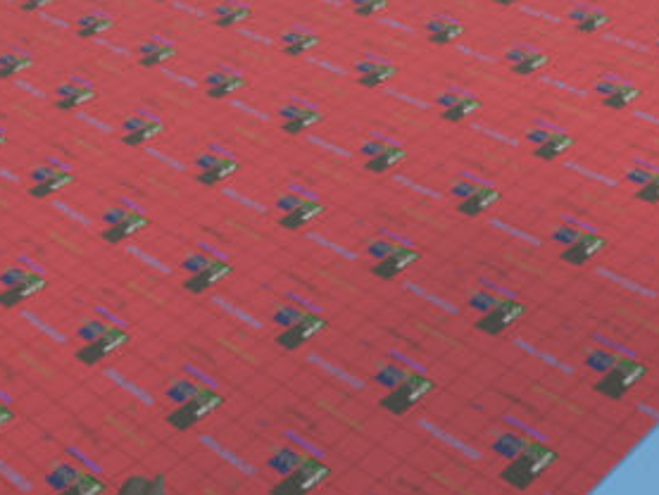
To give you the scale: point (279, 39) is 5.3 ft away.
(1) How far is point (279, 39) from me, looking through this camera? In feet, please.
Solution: The camera is 5.3 ft from point (279, 39).
